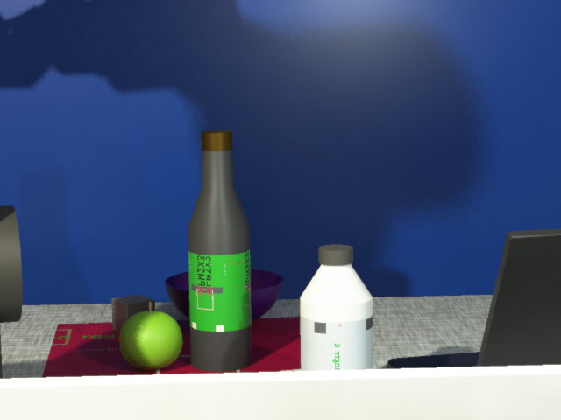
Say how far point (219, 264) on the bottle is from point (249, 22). They're about 21.9 inches apart.
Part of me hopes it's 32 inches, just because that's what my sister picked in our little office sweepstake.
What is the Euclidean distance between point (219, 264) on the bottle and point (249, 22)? Somewhere around 21.9 inches.
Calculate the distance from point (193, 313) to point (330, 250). I get 8.9 inches.
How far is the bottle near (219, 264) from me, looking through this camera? That's 59 inches.
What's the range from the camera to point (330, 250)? I'd say 53.1 inches.
